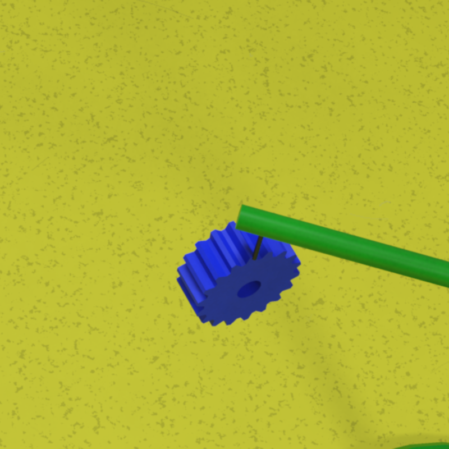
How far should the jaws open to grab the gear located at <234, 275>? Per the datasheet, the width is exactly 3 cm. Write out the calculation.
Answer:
Real size ~ 3.0 cm (given)
No estimate is needed, so the answer is 3.0 cm.
